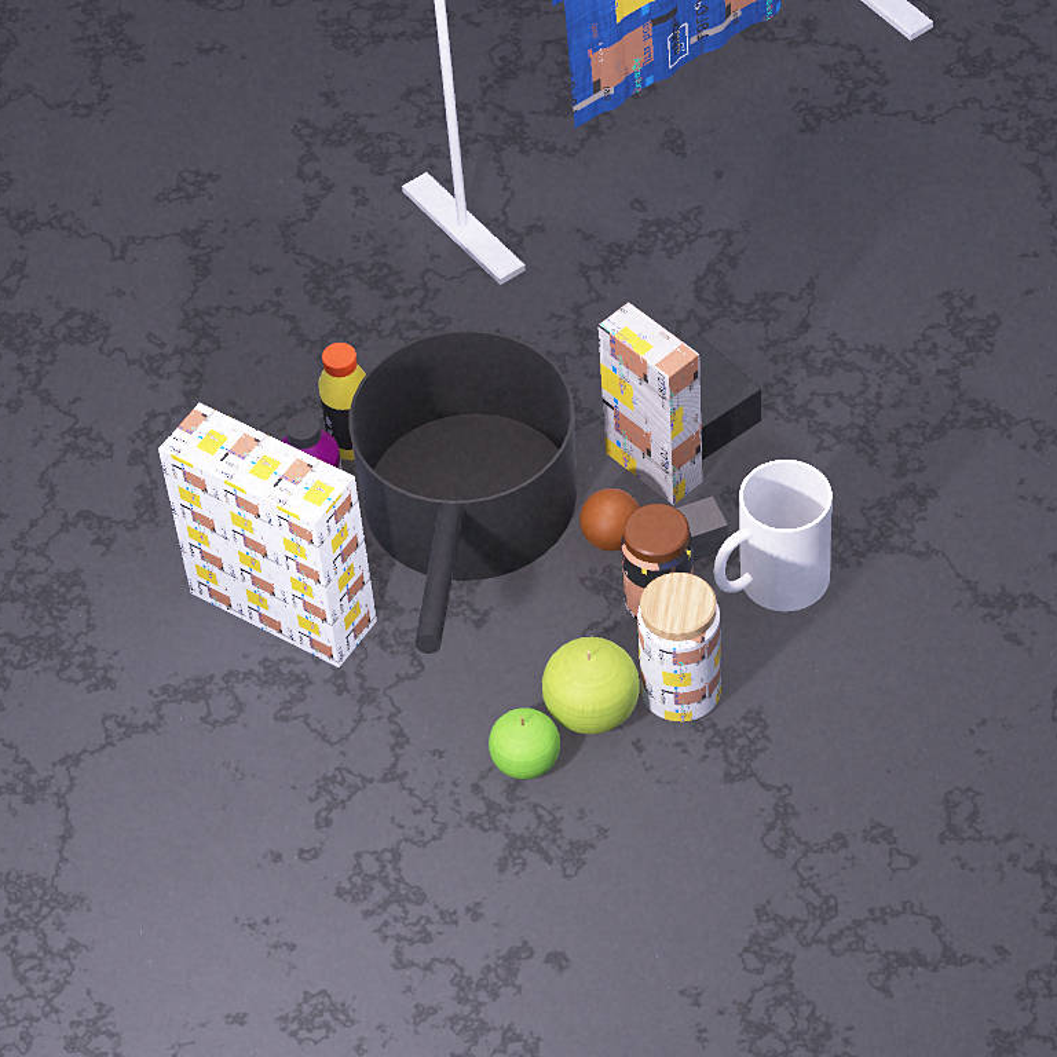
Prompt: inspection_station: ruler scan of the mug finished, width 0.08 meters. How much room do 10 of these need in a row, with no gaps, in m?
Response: 0.8

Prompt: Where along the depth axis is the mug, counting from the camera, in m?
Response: 2.64

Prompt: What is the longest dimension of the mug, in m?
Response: 0.12

